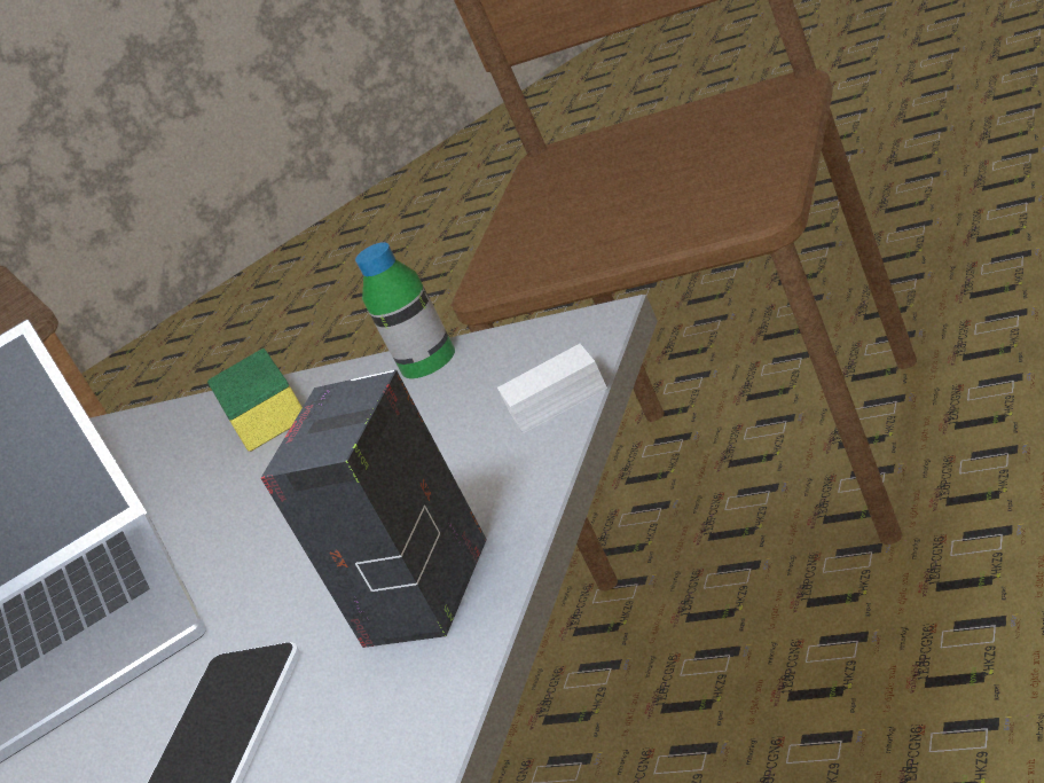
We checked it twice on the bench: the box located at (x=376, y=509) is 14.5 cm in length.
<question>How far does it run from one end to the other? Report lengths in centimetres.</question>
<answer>14.5 cm</answer>
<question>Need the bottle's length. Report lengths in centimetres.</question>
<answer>9.3 cm</answer>
